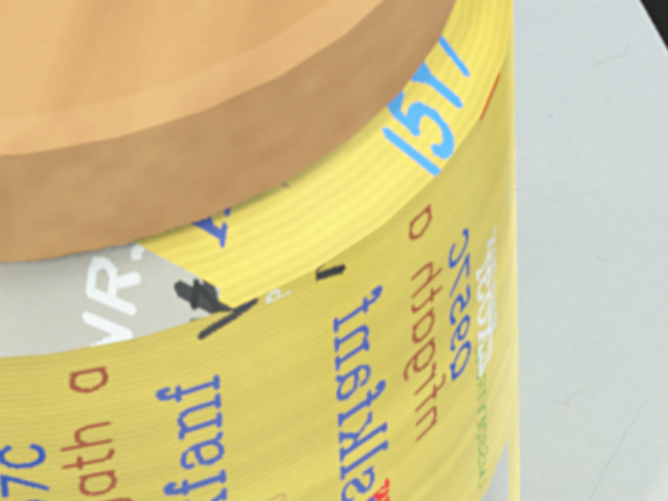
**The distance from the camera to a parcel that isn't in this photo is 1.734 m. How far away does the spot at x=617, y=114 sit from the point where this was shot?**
roughly 0.572 m

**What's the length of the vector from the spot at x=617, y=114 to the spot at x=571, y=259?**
roughly 0.024 m

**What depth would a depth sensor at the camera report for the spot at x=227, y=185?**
roughly 0.418 m

